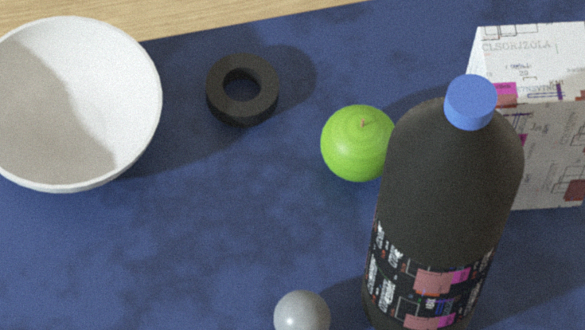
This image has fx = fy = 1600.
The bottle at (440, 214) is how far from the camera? Around 39.5 inches.
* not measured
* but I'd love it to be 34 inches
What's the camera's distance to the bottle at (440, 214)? Around 39.5 inches.
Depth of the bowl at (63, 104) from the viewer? Around 50.9 inches.
